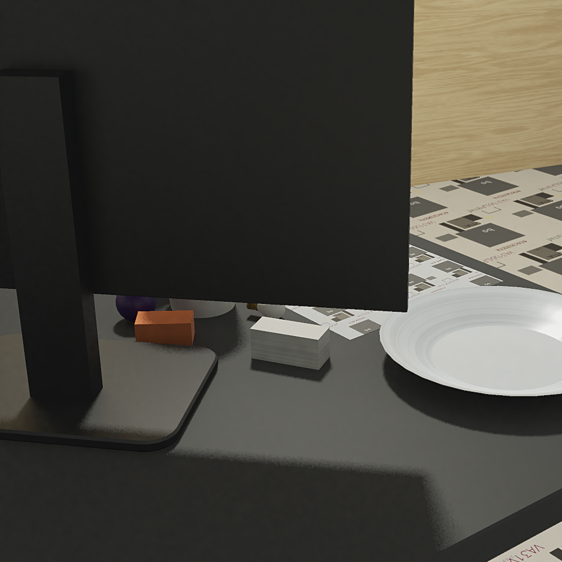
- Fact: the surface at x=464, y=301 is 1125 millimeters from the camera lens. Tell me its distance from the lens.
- 1125 millimeters
